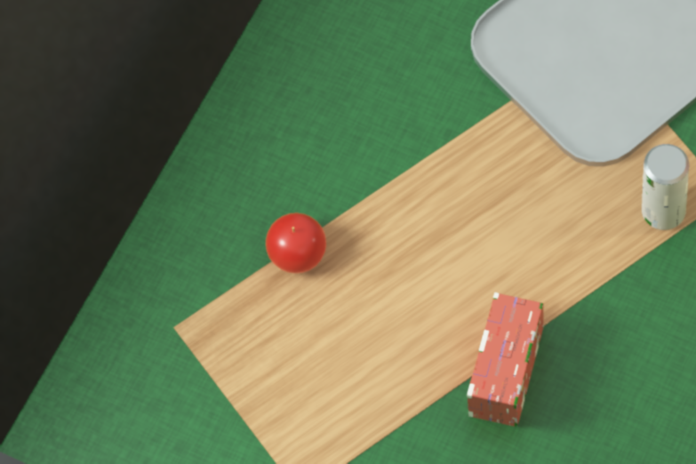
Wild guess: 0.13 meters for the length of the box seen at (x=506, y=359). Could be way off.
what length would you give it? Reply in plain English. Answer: It measures roughly 0.14 meters.
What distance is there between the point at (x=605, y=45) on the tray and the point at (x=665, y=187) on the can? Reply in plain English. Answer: Just about 0.29 meters.
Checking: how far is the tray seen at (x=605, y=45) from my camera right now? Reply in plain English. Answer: It's 3.87 meters away.
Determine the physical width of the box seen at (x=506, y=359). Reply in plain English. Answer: About 0.06 meters across.
